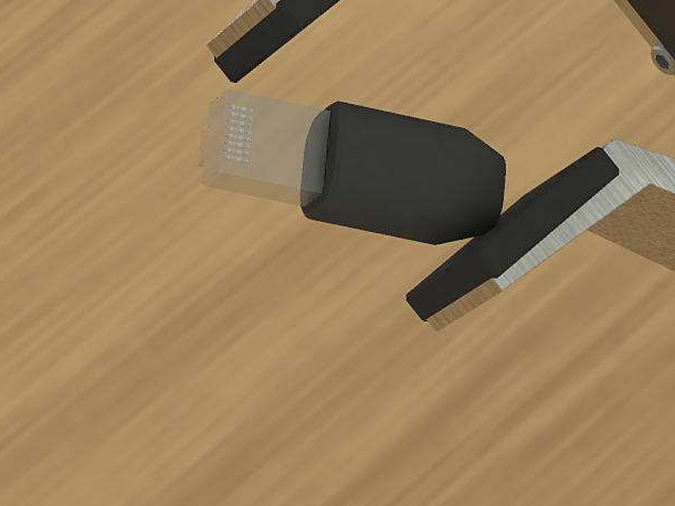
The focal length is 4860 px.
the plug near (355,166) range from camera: 25.1 in
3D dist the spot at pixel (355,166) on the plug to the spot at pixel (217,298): 5 in
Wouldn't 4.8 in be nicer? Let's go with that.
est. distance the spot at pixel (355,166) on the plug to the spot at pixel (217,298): 5 in
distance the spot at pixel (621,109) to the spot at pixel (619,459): 2.9 in
